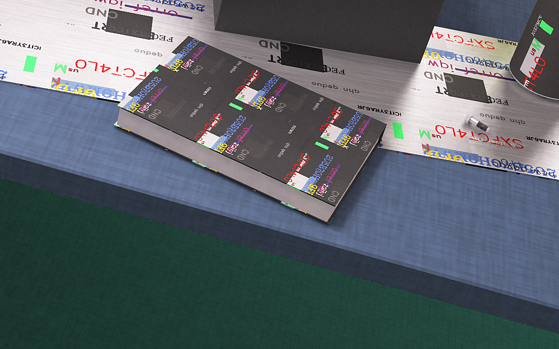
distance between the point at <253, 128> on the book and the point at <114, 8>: 0.211 metres
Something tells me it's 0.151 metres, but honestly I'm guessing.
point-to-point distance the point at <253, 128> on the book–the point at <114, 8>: 0.211 metres
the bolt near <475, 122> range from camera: 1.063 metres
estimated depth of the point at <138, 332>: 1.822 metres
